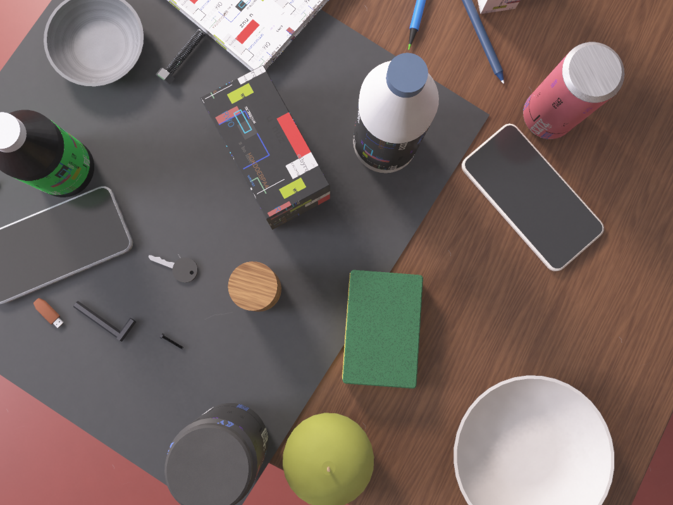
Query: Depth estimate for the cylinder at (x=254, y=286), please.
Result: 66.9 cm
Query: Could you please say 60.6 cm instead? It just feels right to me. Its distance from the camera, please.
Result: 66.9 cm
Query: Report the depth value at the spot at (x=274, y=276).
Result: 67 cm
